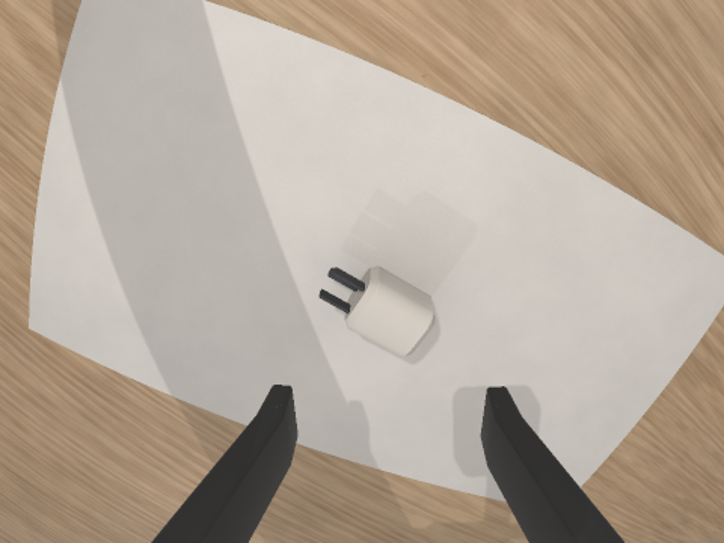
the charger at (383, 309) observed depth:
21 centimeters
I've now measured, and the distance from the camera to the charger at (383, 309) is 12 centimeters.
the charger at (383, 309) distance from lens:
12 centimeters
